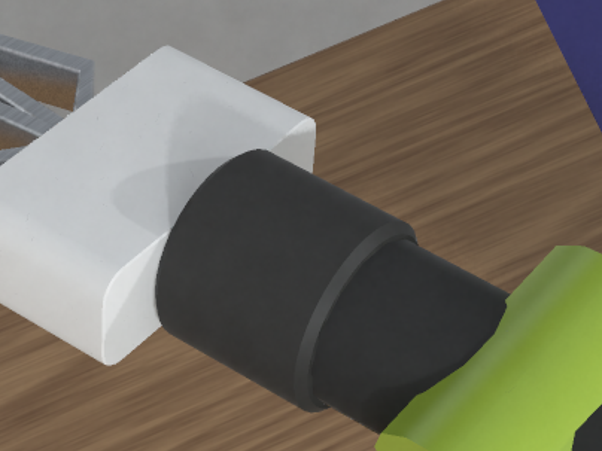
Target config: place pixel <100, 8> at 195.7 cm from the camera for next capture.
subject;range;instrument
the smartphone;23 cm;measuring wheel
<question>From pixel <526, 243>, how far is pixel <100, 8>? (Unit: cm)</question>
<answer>119.6 cm</answer>
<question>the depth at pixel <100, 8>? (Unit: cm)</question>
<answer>216.8 cm</answer>
